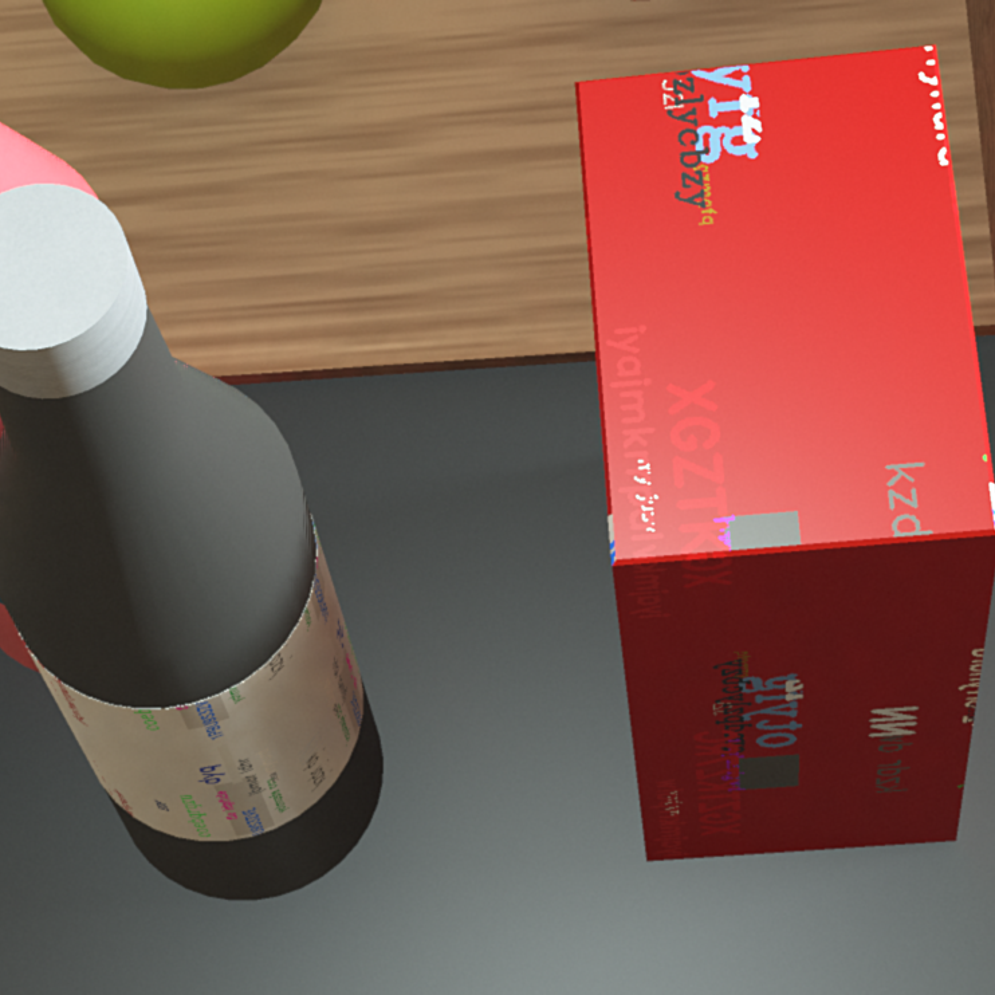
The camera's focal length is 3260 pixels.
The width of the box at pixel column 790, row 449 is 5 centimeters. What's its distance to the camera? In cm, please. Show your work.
Real span ≈ 5.0 cm, as given
Opposite edges: (605, 477), (987, 438)
Apparent span = sqrt((987 - 605)^2 + (477 - 438)^2) = 384 px
Distance from the camera = focal length * real span / apparent span = 3260 * 5.0 / 384 = 42.4 cm
